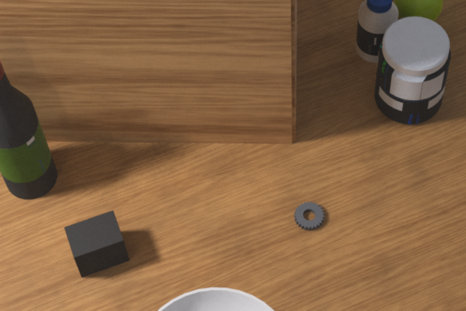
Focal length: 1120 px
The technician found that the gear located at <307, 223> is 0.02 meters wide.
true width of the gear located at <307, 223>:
0.02 meters
